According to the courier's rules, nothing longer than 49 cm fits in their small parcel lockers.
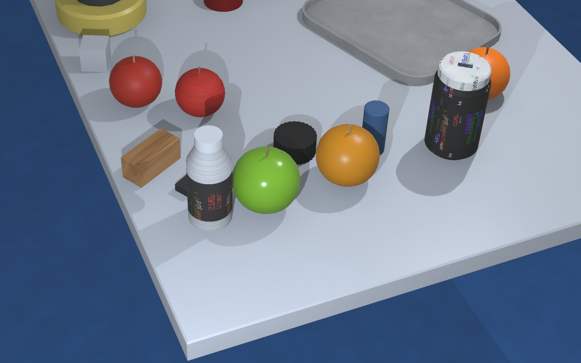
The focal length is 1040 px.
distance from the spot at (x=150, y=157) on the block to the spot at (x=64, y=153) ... 125 cm
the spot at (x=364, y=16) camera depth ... 147 cm
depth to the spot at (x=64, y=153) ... 239 cm
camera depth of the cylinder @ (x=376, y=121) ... 121 cm
